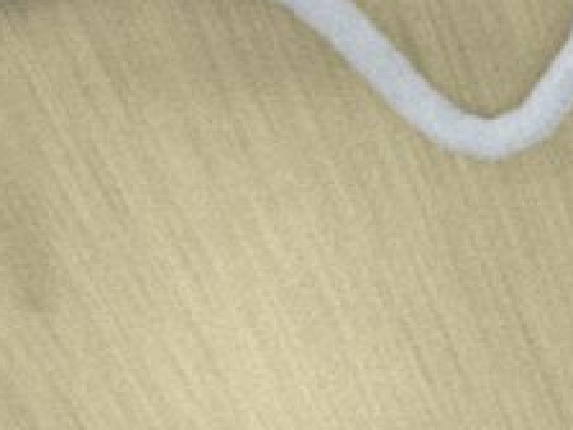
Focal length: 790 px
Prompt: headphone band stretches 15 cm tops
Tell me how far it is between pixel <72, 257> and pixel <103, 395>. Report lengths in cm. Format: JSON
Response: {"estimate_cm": 2.7}

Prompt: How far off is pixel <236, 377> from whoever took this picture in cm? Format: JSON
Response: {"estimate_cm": 14.9}

